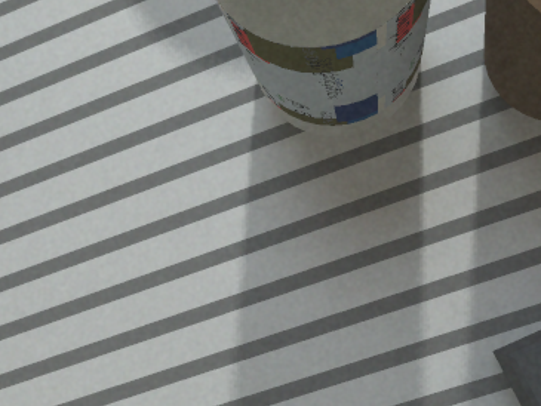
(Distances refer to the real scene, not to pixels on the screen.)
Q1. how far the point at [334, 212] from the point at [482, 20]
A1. 7.7 centimeters

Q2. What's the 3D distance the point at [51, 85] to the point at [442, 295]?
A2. 15.1 centimeters

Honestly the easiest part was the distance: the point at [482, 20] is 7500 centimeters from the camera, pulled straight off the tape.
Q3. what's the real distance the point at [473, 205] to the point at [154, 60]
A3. 11.6 centimeters

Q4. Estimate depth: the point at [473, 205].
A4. 24.5 centimeters

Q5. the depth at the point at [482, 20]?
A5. 7500 centimeters can't be right. It looks like about 25.3 centimeters.

